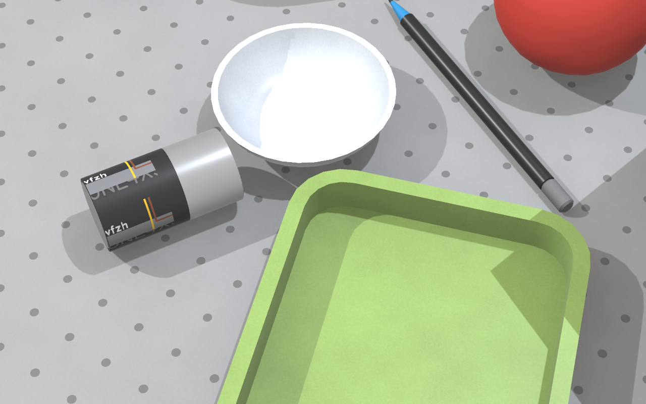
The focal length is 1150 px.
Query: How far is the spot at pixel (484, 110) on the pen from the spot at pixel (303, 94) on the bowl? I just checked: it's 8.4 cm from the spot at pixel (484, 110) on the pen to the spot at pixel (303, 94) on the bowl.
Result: 8.4 cm
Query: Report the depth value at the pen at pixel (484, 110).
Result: 52.5 cm
